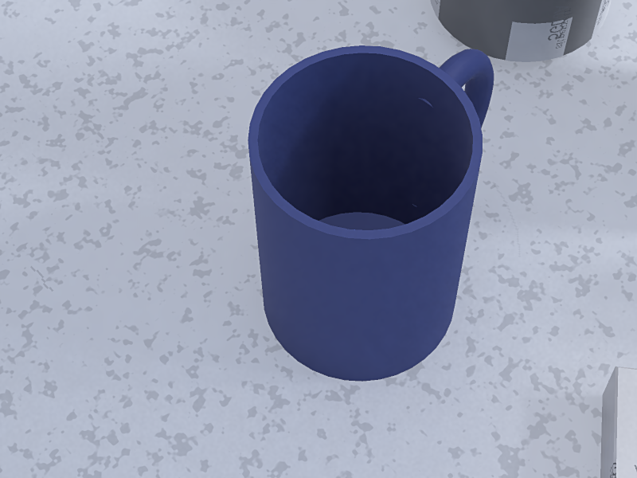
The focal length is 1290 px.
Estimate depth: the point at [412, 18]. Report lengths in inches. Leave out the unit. 21.6
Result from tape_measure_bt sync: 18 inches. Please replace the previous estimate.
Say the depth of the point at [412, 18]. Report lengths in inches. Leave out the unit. 18
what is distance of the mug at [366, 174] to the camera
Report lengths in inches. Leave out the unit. 15.5
